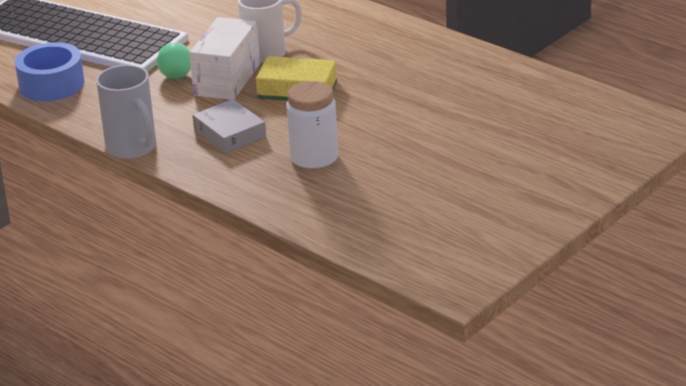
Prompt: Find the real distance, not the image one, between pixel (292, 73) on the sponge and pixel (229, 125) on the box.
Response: 16 centimetres

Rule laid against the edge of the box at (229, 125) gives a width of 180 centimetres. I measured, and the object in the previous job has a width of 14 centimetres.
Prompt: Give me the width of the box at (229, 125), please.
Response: About 8 centimetres, going by the photo. Is 180 centimetres a typo?

